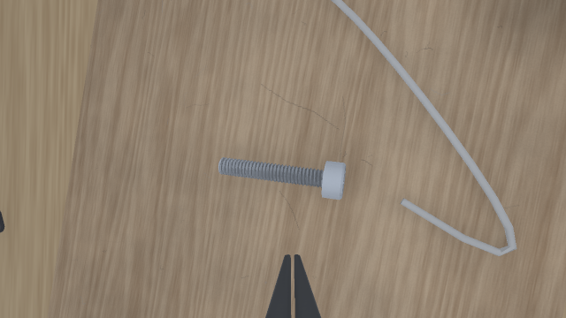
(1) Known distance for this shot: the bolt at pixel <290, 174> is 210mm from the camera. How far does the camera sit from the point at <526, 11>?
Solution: about 192mm
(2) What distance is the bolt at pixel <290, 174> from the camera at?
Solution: 210mm
